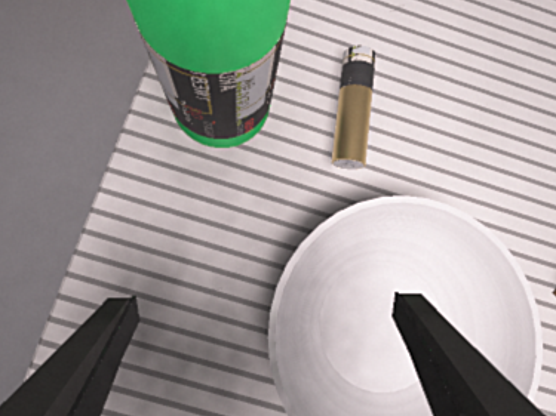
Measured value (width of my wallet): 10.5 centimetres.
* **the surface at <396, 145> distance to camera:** 22.7 centimetres
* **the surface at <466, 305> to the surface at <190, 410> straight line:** 14.8 centimetres
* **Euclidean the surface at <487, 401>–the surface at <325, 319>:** 13.8 centimetres
